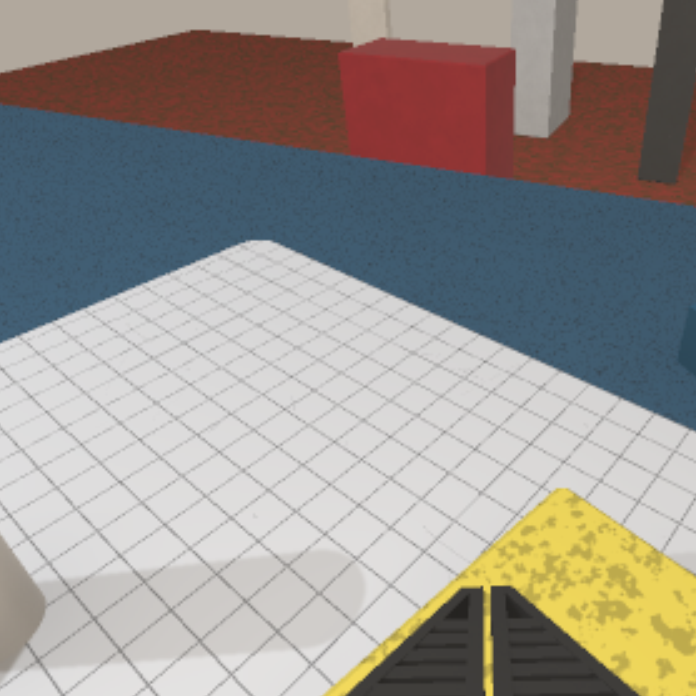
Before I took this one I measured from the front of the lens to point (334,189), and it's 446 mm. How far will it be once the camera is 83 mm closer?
363 mm
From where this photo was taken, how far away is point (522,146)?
approx. 2720 mm
